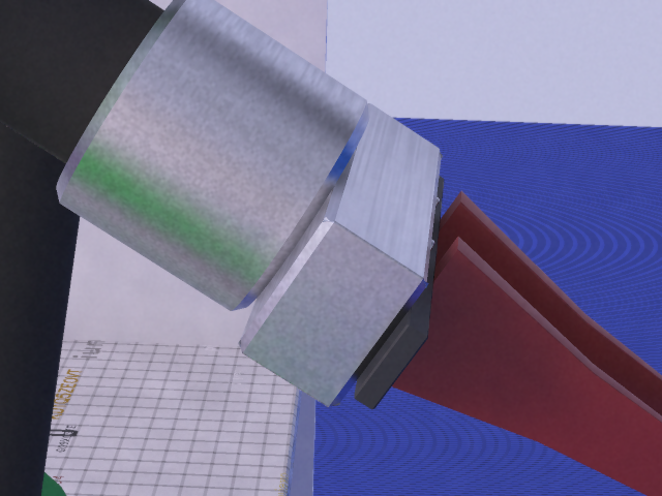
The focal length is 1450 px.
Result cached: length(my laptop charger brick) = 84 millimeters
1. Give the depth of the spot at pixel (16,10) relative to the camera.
The z-distance from the camera to the spot at pixel (16,10) is 358 millimeters.
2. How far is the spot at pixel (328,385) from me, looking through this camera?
The depth of the spot at pixel (328,385) is 350 millimeters.
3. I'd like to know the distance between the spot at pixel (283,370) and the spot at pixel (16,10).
Measured in 3D, the distance from the spot at pixel (283,370) to the spot at pixel (16,10) is 111 millimeters.
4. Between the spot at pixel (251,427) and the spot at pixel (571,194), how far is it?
In the real scene, the spot at pixel (571,194) and the spot at pixel (251,427) are separated by 3130 millimeters, point to point.
